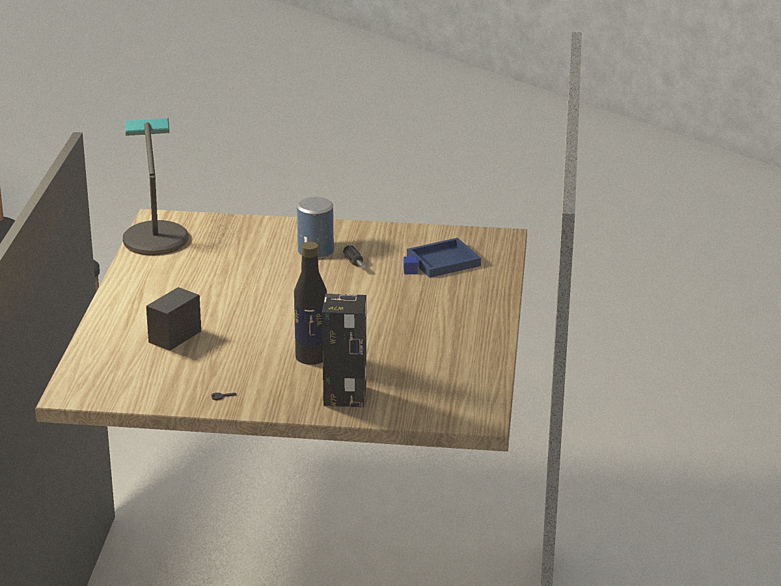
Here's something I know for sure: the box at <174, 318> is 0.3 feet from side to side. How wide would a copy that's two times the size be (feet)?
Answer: Going by the figure you gave, it's 0.6 feet.
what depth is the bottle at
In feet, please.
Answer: The depth is 9.3 feet.
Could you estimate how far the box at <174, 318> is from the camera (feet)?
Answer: 9.5 feet from the camera.
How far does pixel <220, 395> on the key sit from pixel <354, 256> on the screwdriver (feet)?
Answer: Straight line: 1.6 feet.
